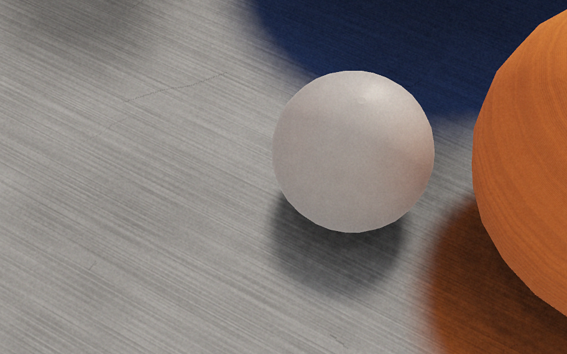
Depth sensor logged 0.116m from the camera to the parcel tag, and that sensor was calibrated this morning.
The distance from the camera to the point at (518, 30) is 0.257m.
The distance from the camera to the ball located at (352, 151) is 0.184m.
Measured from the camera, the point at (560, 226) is 0.161m away.
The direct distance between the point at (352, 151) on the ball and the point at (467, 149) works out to 0.059m.
